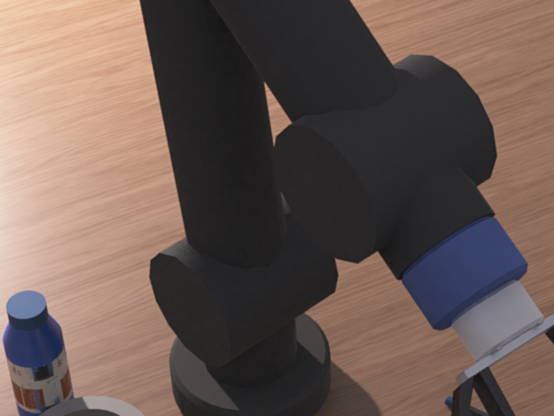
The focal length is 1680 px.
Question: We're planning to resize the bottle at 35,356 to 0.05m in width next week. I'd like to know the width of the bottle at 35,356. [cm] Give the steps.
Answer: Distance ≈ 128.3 cm
Edges: (6, 361), (64, 349)
Span in pixels = √((64 − 6)² + (361 − 349)²) = 59 px
Actual span = distance × span in pixels ÷ focal length = 128.3 × 59 ÷ 1680 = 4.5 cm
